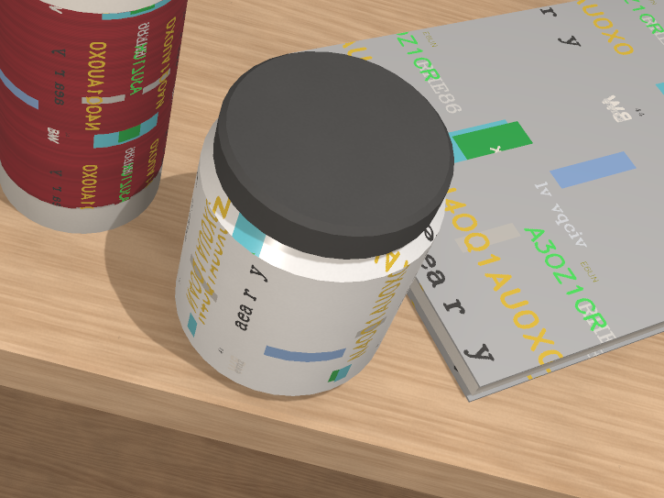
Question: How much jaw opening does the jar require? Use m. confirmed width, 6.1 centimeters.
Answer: 0.061 meters

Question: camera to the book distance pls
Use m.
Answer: 0.365 meters

